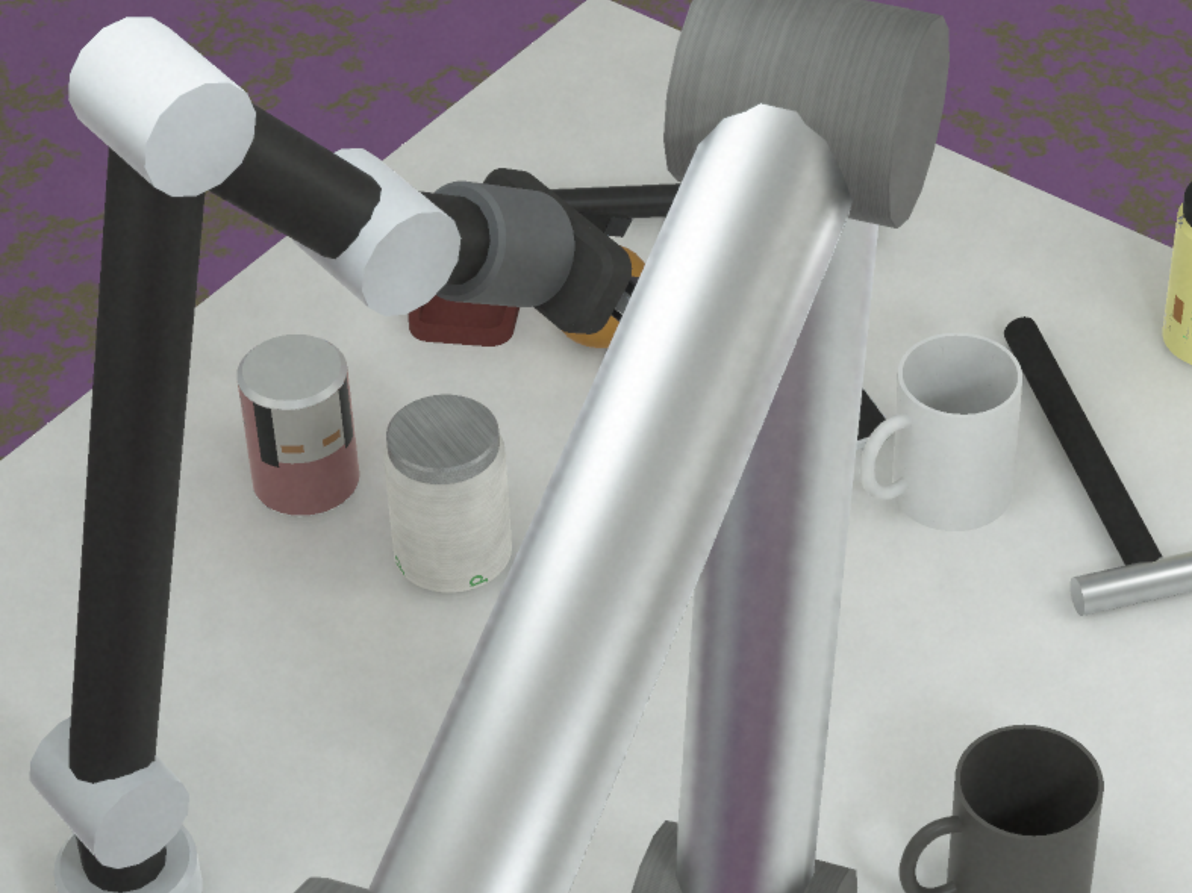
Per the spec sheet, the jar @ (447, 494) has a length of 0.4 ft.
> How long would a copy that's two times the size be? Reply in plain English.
That comes to 0.8 ft.
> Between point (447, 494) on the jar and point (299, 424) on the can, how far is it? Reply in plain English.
Straight line: 0.4 ft.
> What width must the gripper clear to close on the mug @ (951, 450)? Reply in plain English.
0.3 ft wide.
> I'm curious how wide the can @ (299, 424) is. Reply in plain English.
0.2 ft
